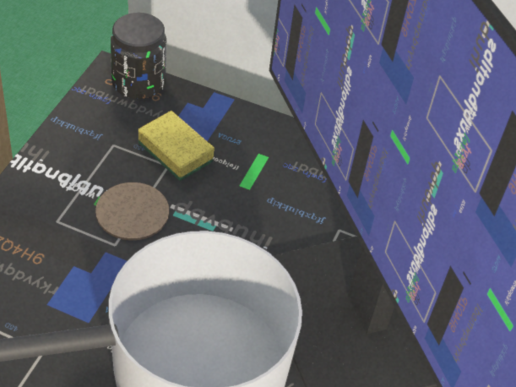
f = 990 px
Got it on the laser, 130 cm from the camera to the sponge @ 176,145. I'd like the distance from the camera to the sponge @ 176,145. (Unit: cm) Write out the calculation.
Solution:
Depth = 130.0 cm (given)
So the depth is 130.0 cm.
